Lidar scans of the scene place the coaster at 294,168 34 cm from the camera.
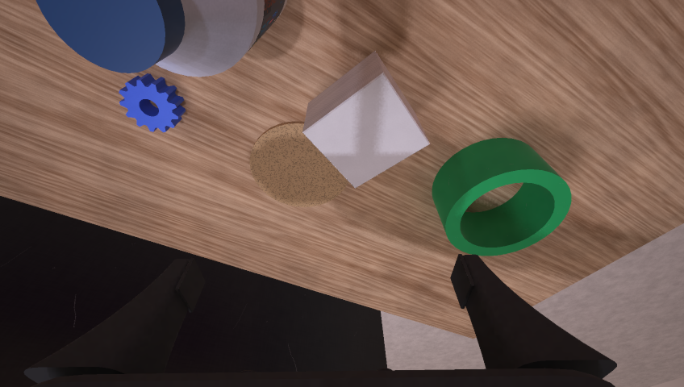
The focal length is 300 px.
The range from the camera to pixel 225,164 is 34 cm.
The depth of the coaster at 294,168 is 34 cm.
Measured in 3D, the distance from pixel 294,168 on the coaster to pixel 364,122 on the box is 13 cm.
